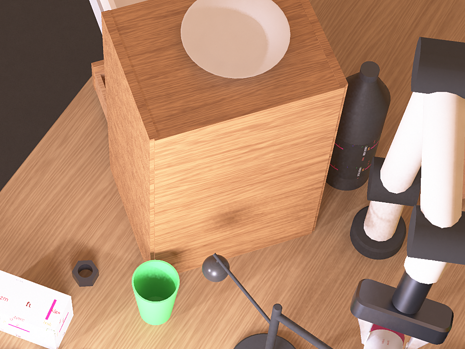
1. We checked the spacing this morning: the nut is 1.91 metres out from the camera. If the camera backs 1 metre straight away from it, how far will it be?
2.91 metres.
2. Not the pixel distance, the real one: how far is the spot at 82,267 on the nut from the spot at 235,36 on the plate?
~0.45 metres.
